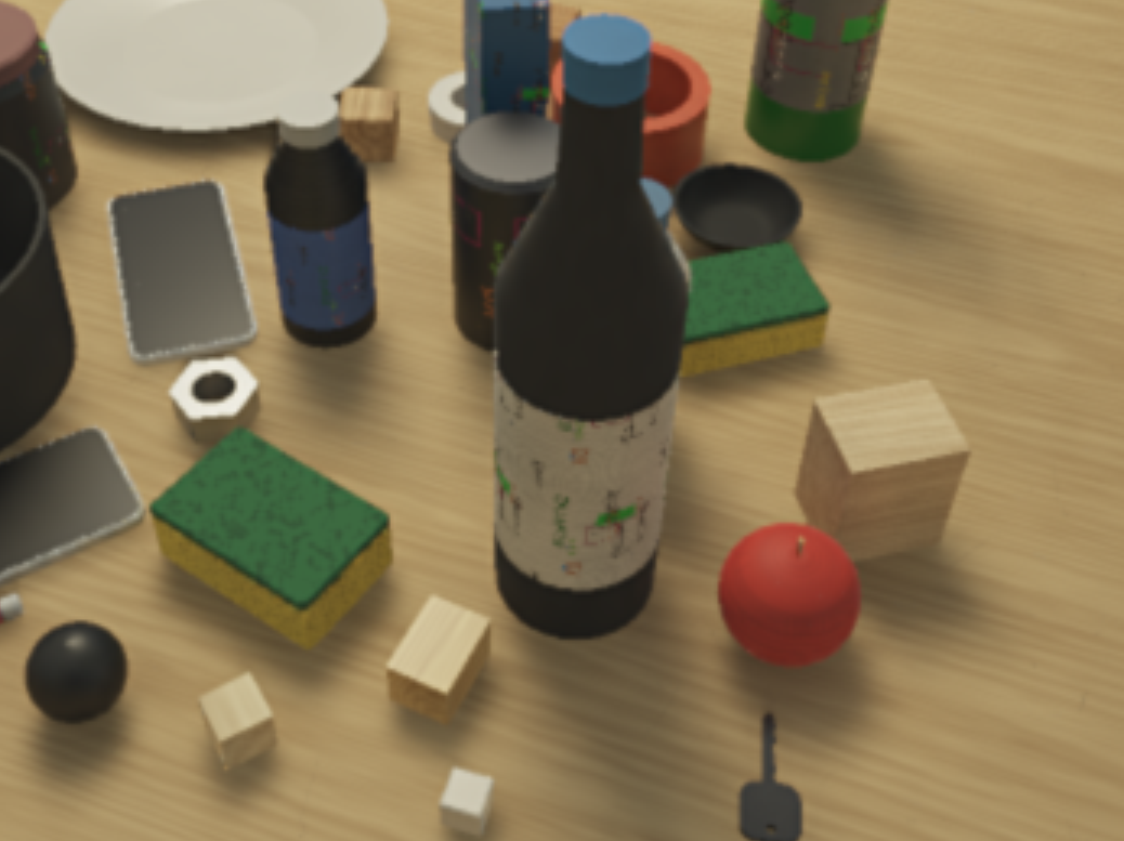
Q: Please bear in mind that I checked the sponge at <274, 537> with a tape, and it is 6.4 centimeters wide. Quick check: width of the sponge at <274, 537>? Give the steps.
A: True size ~ 6.4 cm (from the question)
No estimate is needed, so the answer is 6.4 cm.
